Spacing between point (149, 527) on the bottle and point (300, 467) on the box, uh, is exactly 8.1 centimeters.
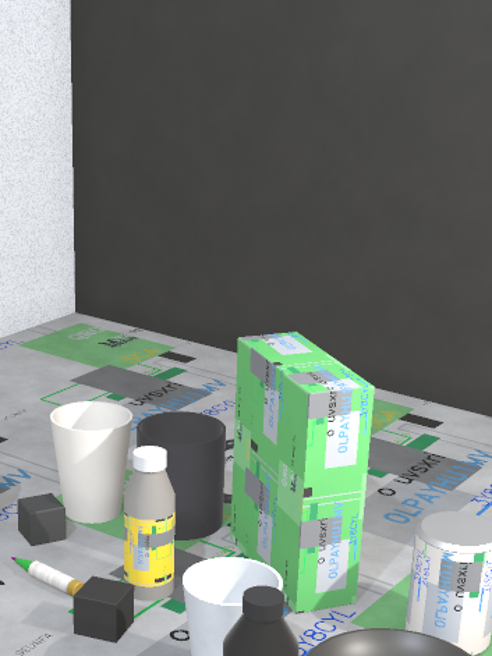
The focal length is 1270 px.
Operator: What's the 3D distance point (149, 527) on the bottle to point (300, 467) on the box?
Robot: 8.1 centimeters.
